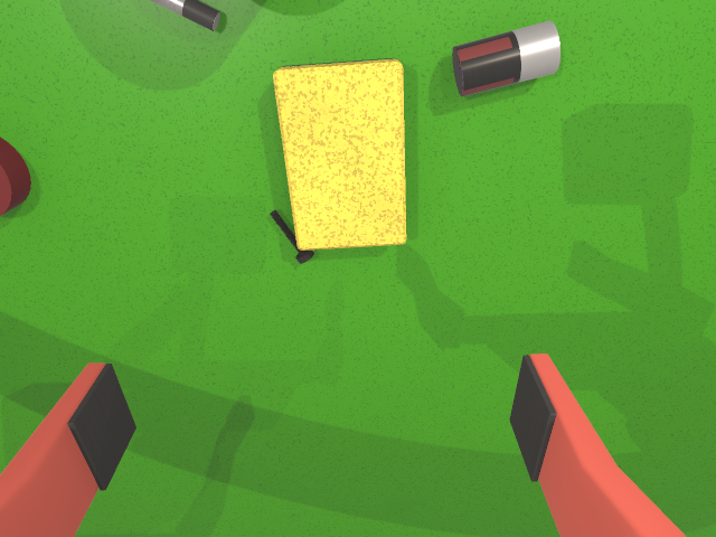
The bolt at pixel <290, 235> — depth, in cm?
about 30.5 cm
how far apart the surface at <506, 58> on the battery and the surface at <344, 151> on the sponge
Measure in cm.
about 9.5 cm
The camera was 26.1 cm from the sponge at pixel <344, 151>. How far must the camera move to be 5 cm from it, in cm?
21.1 cm
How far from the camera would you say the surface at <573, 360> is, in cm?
about 36.4 cm
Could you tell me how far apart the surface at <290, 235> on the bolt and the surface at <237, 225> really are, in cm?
about 3.7 cm
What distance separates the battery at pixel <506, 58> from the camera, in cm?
about 23.9 cm
